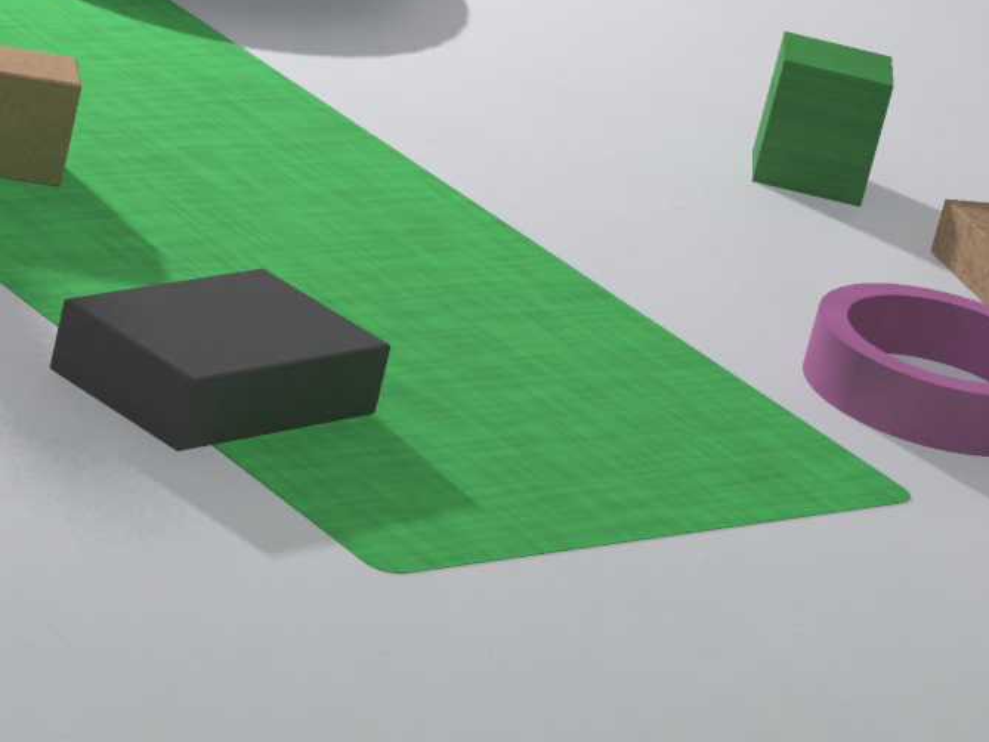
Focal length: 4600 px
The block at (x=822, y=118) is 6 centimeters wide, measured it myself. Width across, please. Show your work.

True size = 6.0 cm (as stated)
There's nothing to calculate: the width is 6.0 cm.
